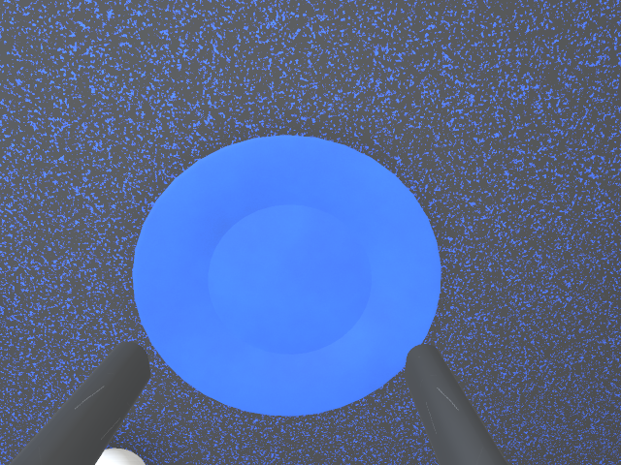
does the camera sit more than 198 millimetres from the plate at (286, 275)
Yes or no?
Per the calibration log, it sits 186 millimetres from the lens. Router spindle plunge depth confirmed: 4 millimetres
no
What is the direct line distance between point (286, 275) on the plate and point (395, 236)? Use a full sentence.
Taking depth into account, point (286, 275) on the plate and point (395, 236) are 67 millimetres apart.
